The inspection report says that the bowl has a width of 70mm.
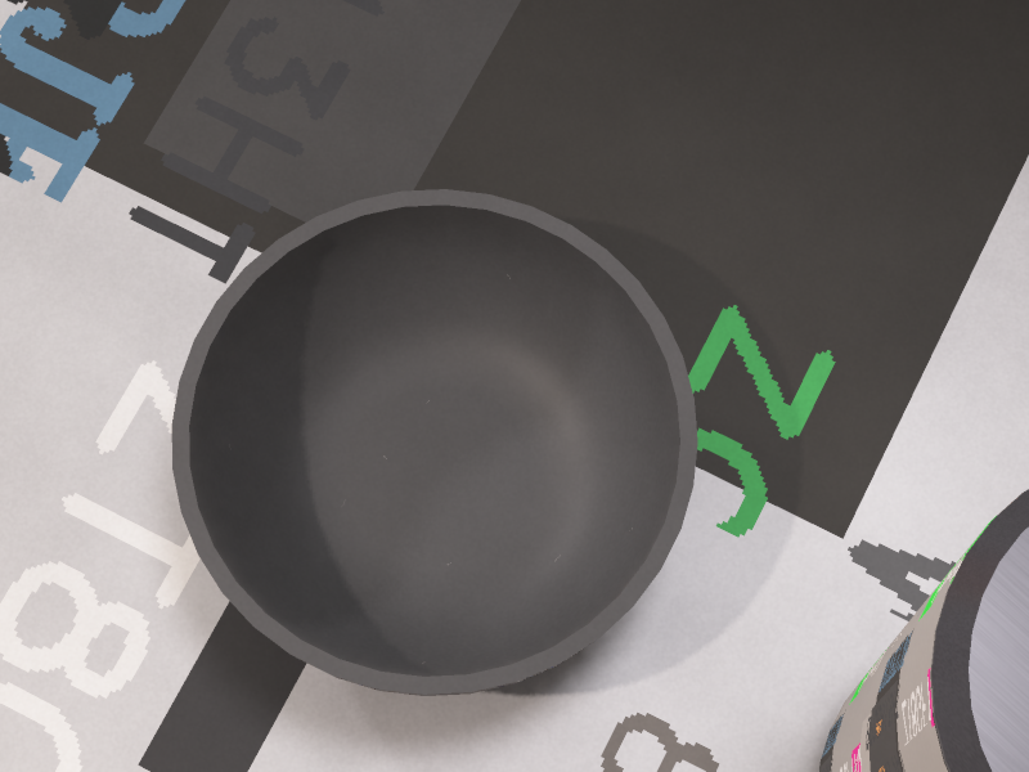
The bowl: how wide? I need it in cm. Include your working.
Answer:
Physical size ~ 7.0 cm (your figure)
Answer: 7.0 cm
